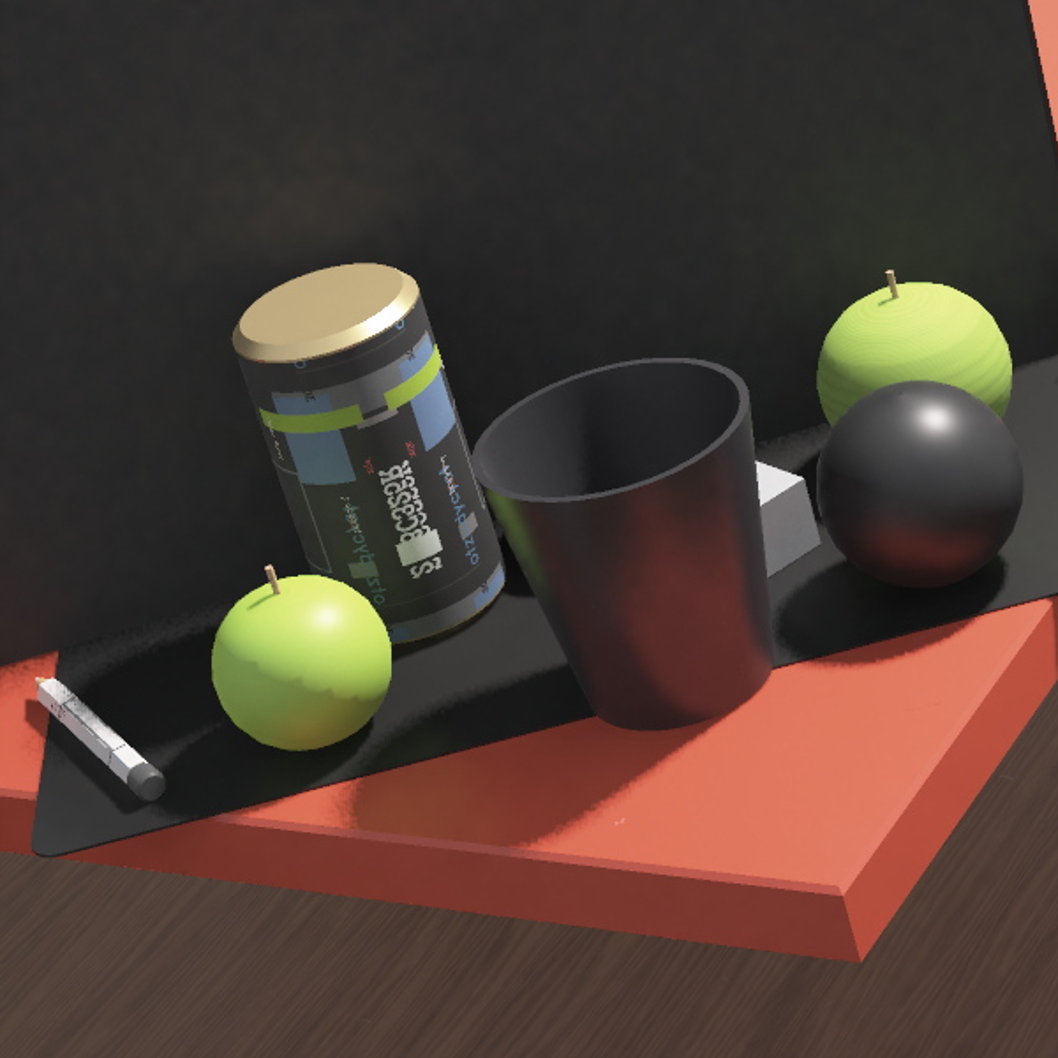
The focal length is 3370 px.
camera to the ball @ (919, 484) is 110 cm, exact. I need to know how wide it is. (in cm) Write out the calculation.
Distance = 110.0 cm (from the question)
Endpoints: (817, 484), (1023, 484)
Size in the image = 1023 - 817 = 206 px
Real size = distance * size in the image / focal length = 110.0 * 206 / 3370 = 6.7 cm
